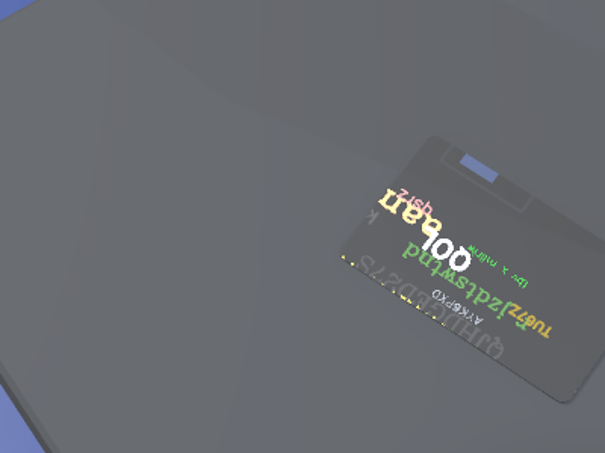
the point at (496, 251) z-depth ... 62.3 centimetres
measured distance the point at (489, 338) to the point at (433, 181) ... 5.7 centimetres
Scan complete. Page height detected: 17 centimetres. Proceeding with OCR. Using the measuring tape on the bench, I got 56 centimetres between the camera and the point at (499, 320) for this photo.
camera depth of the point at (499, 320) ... 56 centimetres
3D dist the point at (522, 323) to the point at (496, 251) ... 2.3 centimetres
